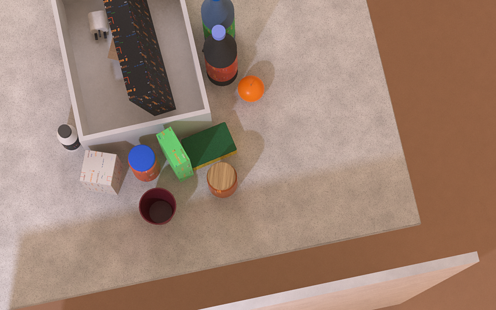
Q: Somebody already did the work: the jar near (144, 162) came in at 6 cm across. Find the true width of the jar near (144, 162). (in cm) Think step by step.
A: Actual size ≈ 6.0 cm (from the question)
There's nothing to calculate: the width is 6.0 cm.
